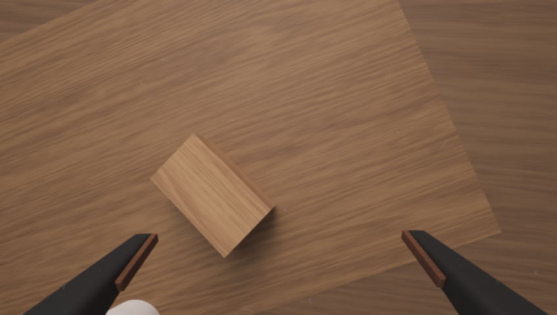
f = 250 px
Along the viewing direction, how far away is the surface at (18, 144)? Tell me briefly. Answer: About 9.9 inches from the camera.
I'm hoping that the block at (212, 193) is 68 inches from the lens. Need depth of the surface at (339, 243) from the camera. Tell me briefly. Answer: Roughly 8.4 inches from the viewpoint.
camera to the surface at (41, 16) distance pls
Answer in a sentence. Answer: The camera is 10.2 inches from the surface at (41, 16).
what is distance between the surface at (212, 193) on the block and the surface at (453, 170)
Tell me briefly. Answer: Close to 7.7 inches.
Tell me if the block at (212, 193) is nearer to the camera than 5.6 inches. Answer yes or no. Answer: no
